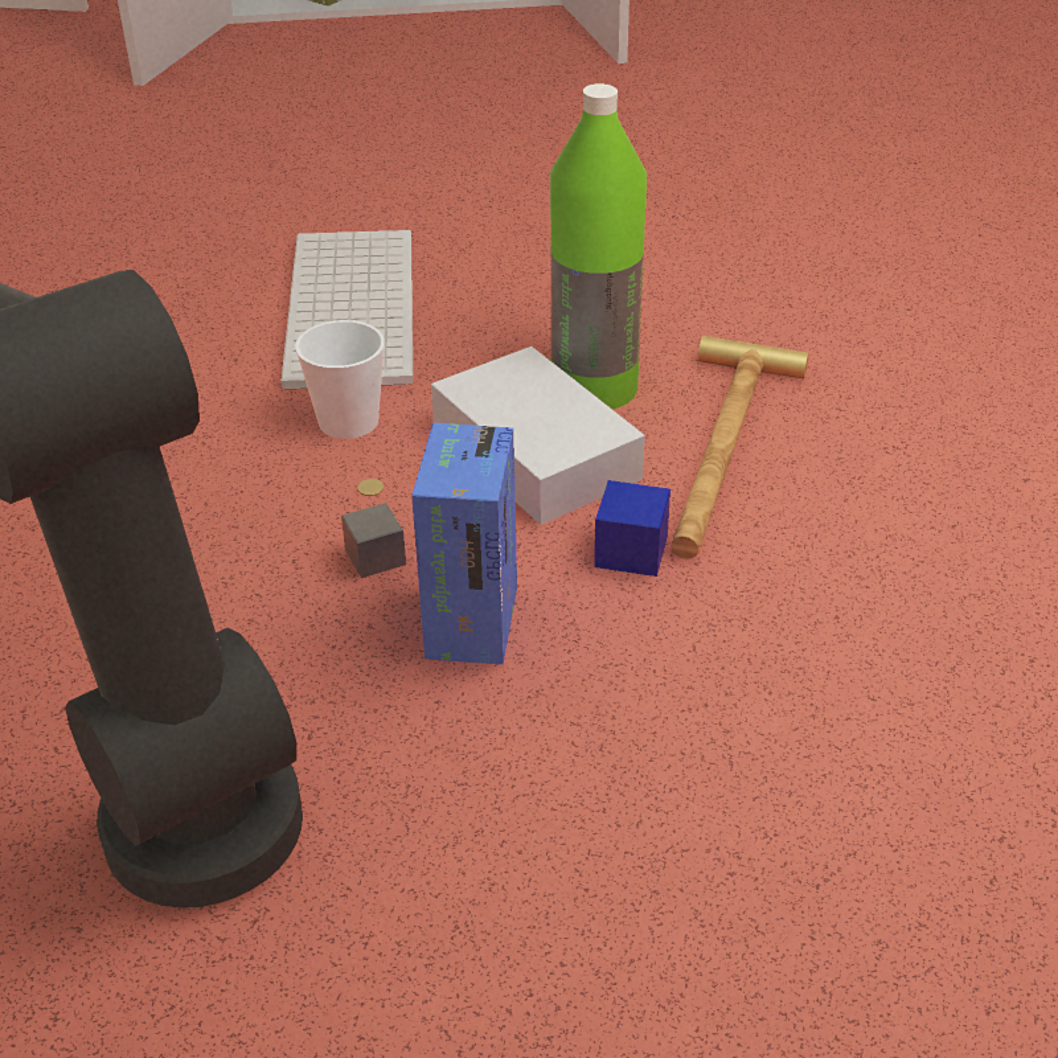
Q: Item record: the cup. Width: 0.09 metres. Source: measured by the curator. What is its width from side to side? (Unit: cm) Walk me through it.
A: True size ≈ 9.0 cm, as given
No estimate is needed, so the answer is 9.0 cm.
